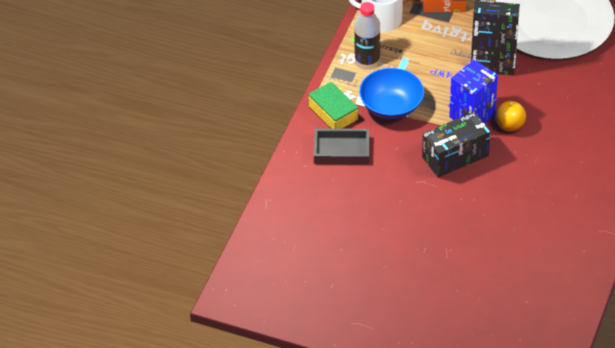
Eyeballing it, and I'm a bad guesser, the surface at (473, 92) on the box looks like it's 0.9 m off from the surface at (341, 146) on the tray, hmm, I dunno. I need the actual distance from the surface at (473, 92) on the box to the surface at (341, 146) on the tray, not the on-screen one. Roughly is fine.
About 0.3 m, straight-line.
